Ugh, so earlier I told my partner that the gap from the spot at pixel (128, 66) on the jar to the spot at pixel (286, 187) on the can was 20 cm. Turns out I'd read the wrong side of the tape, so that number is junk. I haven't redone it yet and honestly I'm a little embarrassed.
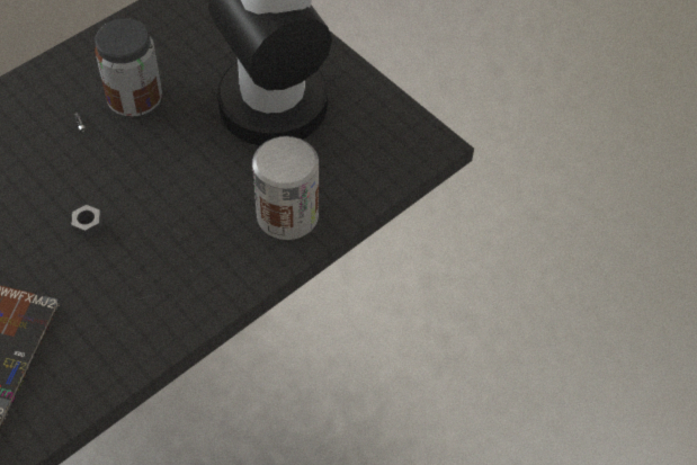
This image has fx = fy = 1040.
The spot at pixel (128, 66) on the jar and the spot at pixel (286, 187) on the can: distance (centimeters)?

27.4 cm

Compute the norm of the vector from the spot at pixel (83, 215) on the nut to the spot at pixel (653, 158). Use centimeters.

139.7 cm

